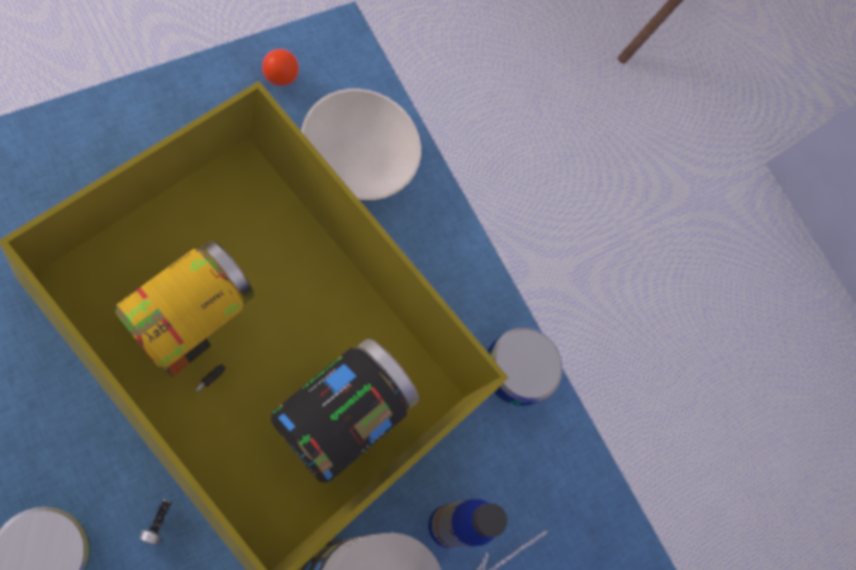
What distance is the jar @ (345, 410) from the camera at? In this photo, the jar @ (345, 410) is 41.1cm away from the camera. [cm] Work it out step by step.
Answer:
Depth ≈ 41.1 cm (as stated)
Answer: 41.1 cm
